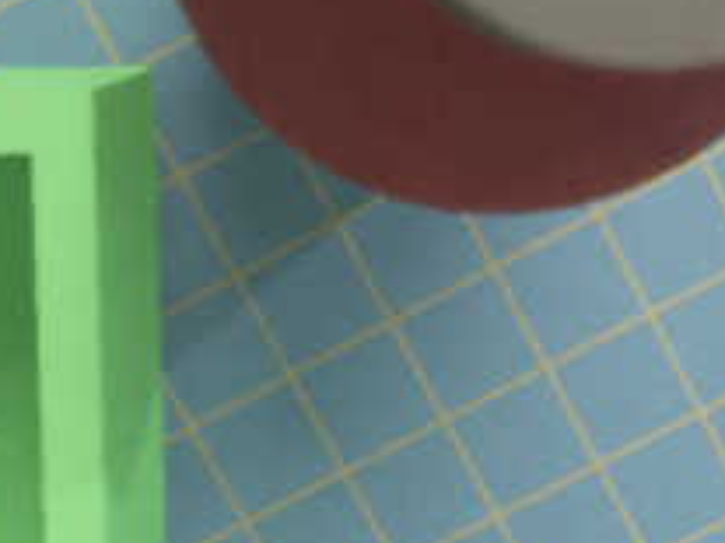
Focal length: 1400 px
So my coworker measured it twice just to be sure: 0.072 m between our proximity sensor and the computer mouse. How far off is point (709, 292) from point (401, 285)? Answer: around 0.047 m
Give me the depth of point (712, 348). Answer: around 0.223 m
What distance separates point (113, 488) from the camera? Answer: around 0.147 m
